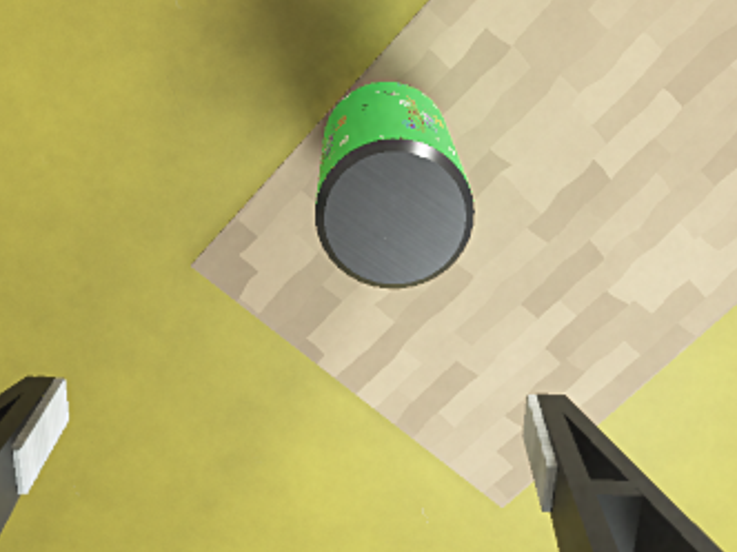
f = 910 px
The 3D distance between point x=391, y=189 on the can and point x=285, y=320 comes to 17.9 cm.
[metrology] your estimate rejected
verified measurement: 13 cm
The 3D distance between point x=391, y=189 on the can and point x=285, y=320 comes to 13 cm.
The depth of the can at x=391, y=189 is 26.5 cm.
